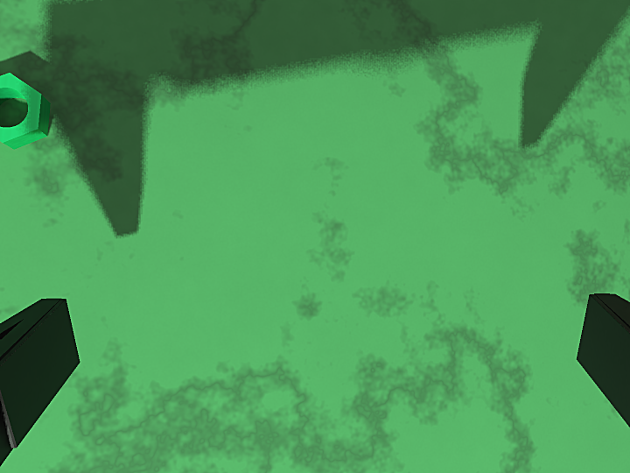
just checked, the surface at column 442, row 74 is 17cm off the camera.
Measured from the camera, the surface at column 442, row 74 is 17cm away.
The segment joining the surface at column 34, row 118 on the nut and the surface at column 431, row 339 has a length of 13cm.
